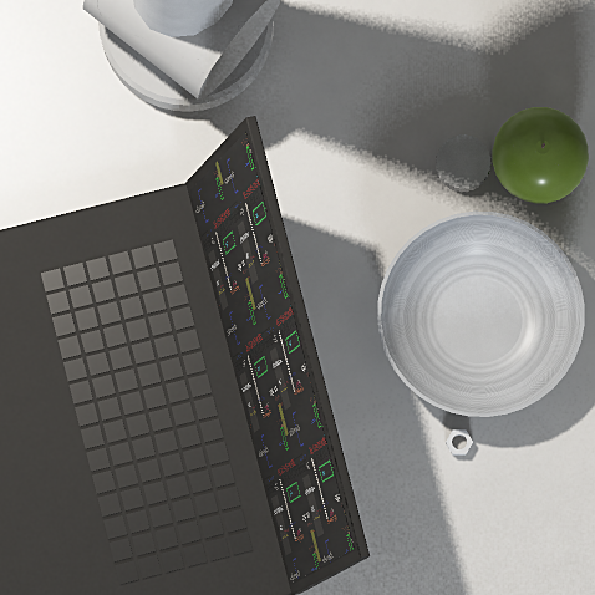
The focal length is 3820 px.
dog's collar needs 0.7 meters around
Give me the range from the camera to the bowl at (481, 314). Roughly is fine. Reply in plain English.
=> Along the camera's viewing axis, the bowl at (481, 314) is 3.1 meters out.
